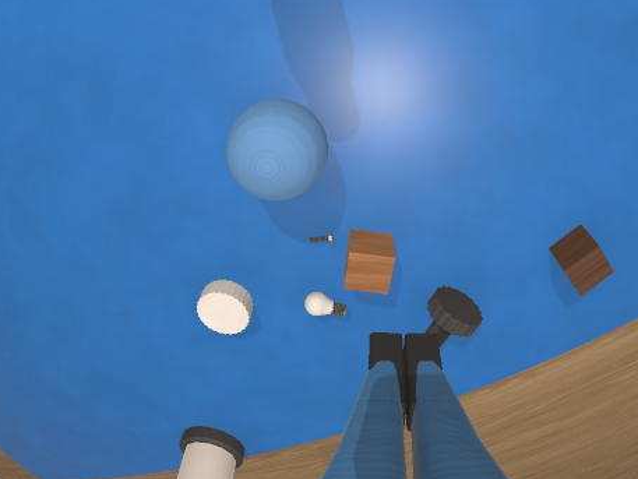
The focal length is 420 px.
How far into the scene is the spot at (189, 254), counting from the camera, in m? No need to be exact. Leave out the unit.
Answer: 0.36
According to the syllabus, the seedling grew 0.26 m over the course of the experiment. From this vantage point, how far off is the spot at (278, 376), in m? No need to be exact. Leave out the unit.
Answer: 0.43
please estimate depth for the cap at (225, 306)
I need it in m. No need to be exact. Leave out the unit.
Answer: 0.36
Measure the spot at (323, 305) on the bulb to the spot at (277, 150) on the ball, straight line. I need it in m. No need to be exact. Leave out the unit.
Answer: 0.16
